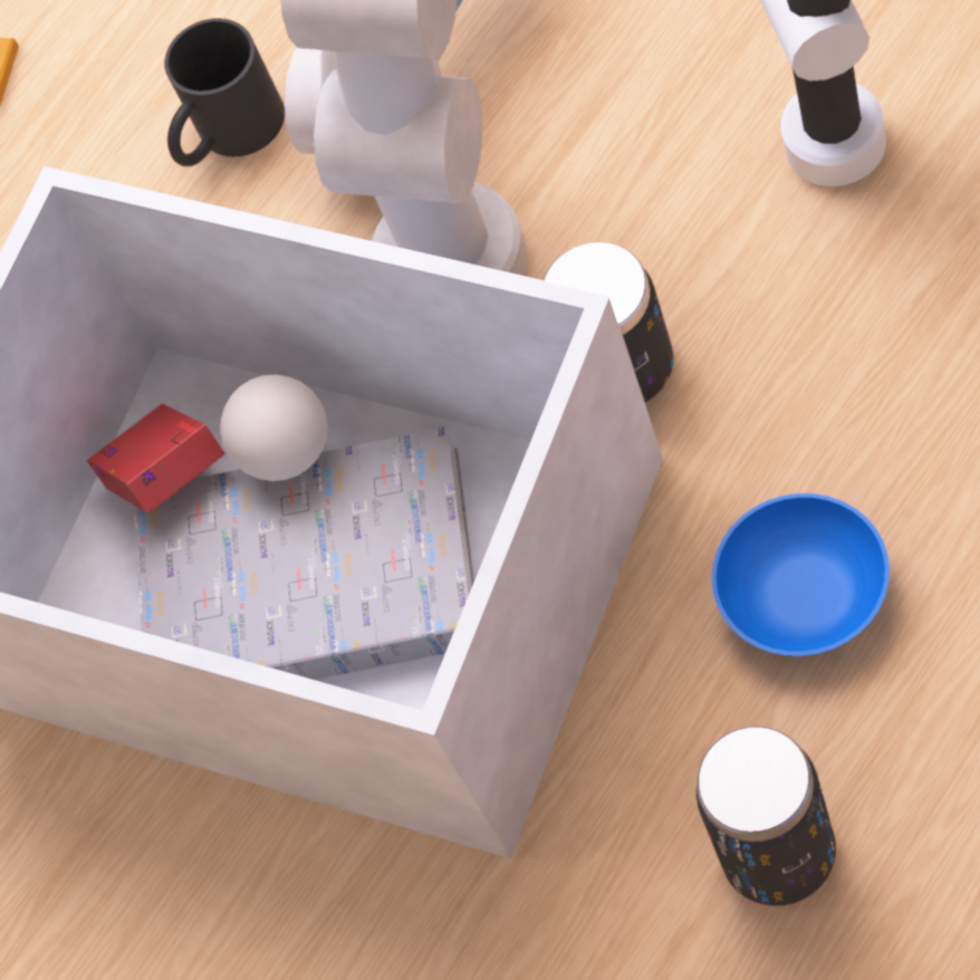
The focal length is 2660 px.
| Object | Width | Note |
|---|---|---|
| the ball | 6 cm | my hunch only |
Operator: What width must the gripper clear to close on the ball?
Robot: ~7 cm
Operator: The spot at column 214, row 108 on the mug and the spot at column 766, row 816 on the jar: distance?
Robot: ~72 cm
